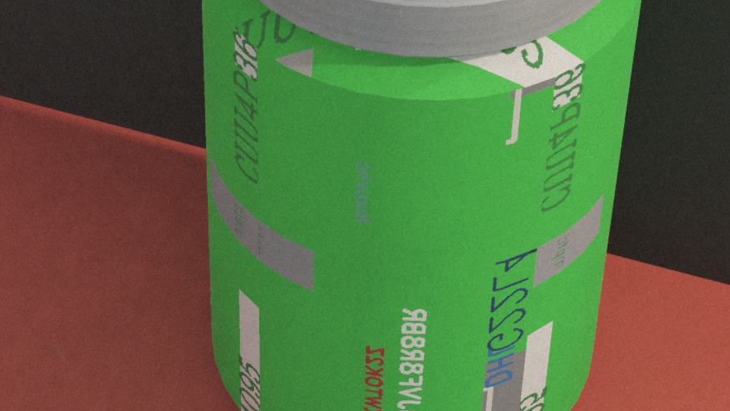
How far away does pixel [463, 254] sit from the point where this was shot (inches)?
17.1 inches.
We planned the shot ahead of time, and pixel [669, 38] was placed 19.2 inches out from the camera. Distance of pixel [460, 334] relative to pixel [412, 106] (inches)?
2.4 inches.
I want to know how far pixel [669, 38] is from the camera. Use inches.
19.2 inches.
